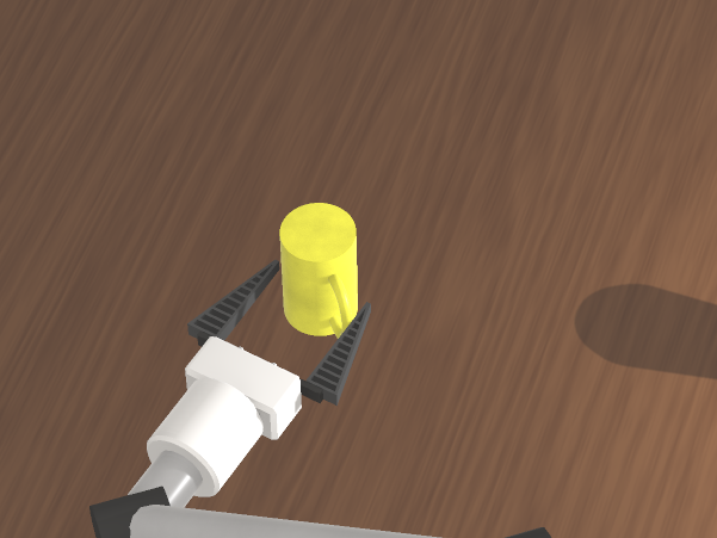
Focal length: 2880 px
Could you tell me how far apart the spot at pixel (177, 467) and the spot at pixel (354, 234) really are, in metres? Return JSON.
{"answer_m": 0.3}
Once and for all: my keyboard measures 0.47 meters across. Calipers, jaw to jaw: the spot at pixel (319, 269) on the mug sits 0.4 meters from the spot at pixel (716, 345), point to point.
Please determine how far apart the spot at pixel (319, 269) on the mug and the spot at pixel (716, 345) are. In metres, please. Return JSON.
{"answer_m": 0.4}
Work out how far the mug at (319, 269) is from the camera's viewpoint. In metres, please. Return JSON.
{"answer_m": 2.4}
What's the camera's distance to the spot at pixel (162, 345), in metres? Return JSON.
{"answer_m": 2.6}
